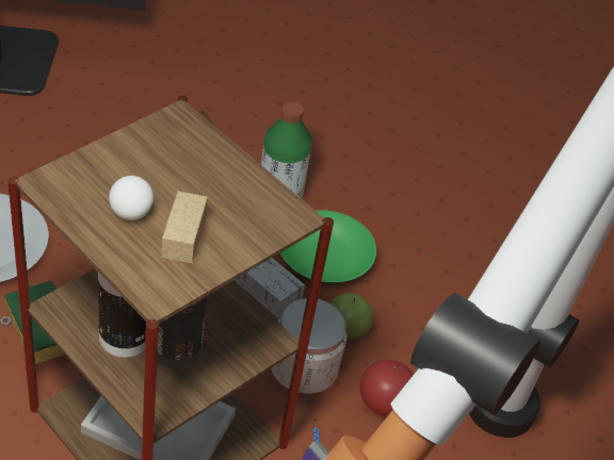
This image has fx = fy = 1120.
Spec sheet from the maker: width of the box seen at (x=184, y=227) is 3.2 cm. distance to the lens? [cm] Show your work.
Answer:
Actual size = 3.2 cm (from the question)
Edges: (168, 222), (201, 232)
Size in the image = sqrt((201 - 168)**2 + (232 - 222)**2) = 34 px
Distance from the camera = focal length * actual size / size in the image = 1120 * 3.2 / 34 = 105.4 cm
